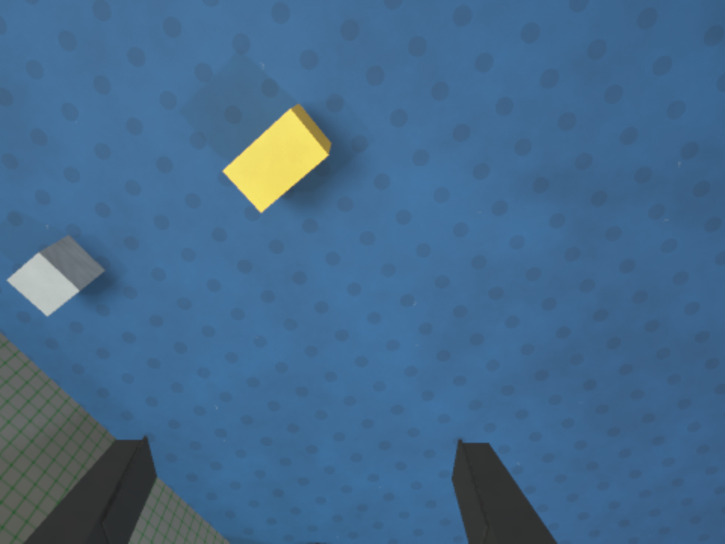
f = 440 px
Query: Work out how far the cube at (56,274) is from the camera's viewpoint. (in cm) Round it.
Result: 34 cm
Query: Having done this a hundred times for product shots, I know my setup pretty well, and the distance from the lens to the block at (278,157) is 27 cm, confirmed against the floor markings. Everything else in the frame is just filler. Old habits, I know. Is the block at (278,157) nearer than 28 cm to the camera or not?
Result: yes
